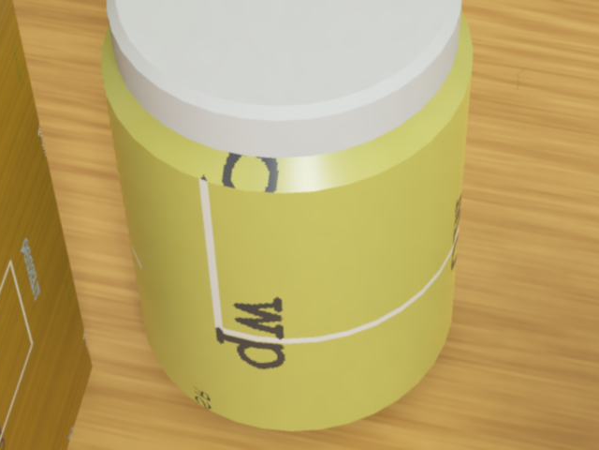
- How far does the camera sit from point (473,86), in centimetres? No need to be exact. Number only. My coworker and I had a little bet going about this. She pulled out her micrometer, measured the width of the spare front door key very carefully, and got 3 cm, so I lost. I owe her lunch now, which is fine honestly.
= 48
